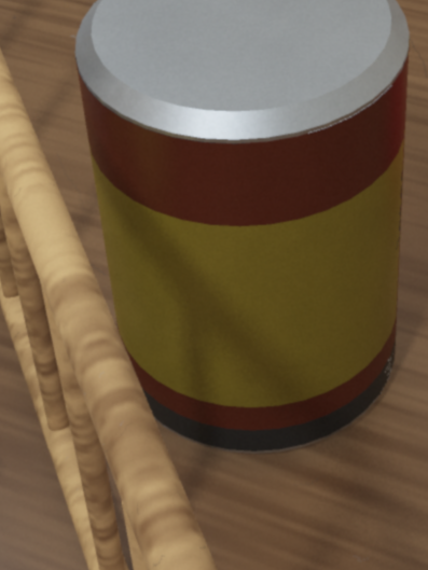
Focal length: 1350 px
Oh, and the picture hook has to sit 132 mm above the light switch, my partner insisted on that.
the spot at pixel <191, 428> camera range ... 343 mm
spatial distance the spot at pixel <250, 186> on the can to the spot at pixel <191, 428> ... 86 mm
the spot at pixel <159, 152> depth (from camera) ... 280 mm
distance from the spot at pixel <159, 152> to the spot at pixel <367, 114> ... 44 mm
